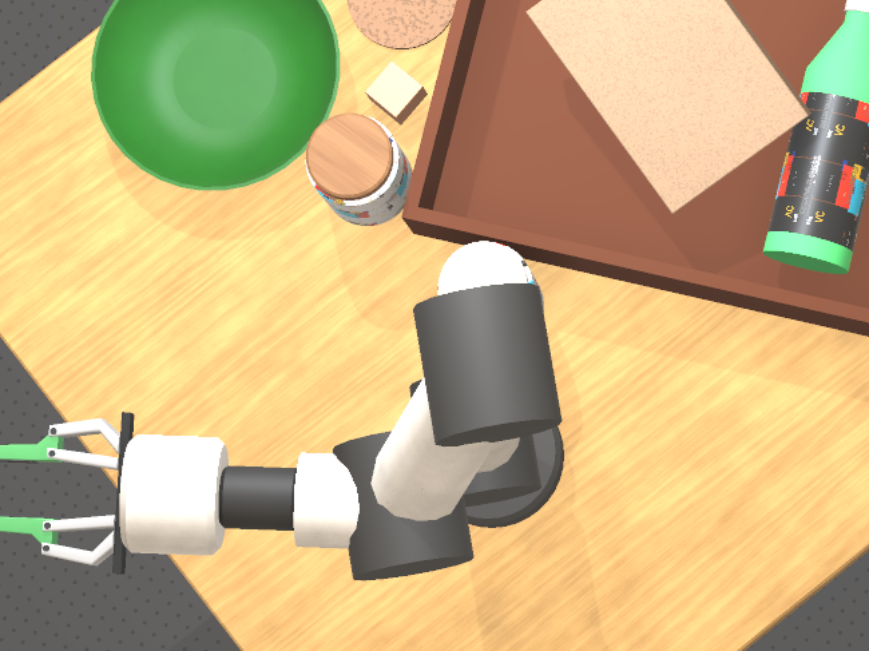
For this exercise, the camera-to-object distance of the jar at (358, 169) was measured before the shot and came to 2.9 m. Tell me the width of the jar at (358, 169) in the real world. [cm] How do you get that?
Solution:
Depth ≈ 290.0 cm (as stated)
Edges: (322, 196), (395, 142)
Apparent size = √((395 − 322)² + (196 − 142)²) = 91 px
Focal length ≈ 3930 px
Actual size = depth × apparent size / focal length = 290.0 × 91 / 3930 = 6.7 cm
